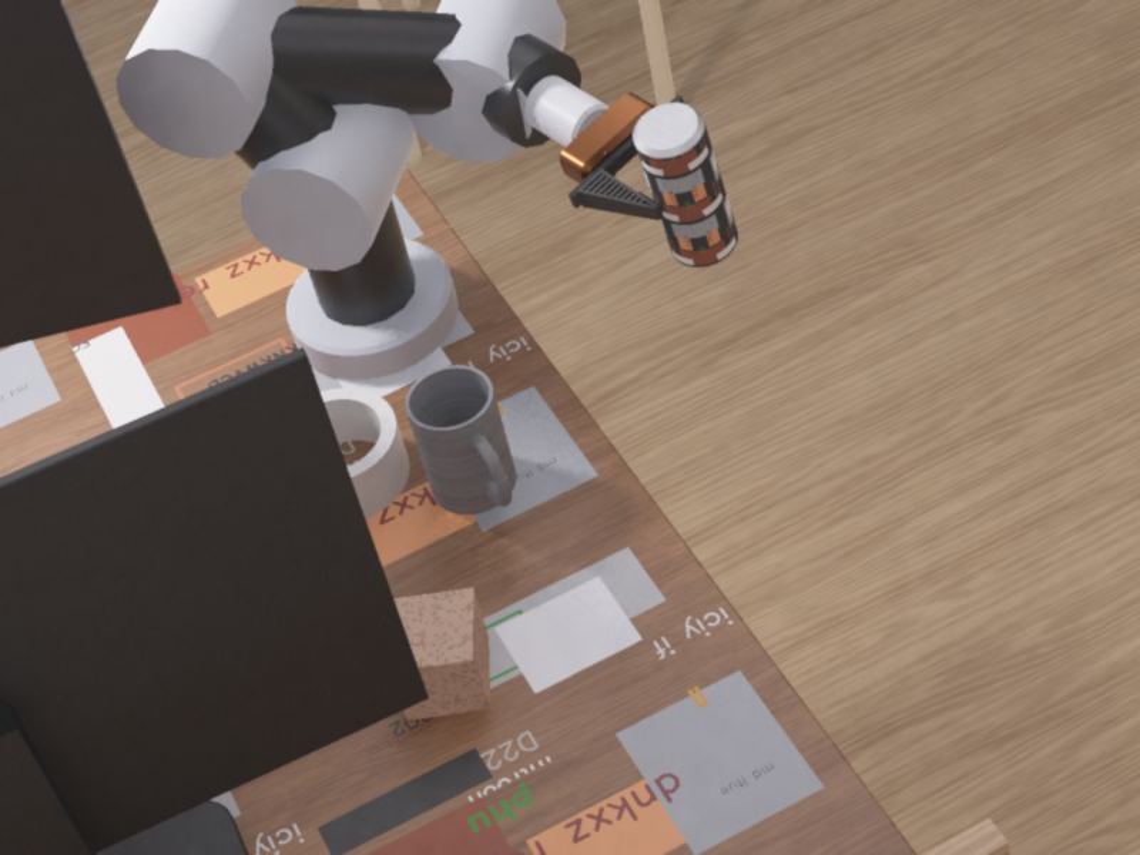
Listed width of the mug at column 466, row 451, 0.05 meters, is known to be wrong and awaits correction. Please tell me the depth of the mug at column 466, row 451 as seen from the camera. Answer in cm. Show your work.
Real span: about 6.6 cm
Edge pixels: (419, 452), (504, 428)
Span in the image = sqrt((504 - 419)^2 + (452 - 428)^2) = 88 px
Focal length: about 2300 px
Depth = focal length * real span / span in the image = 2300 * 6.6 / 88 = 172.5 cm
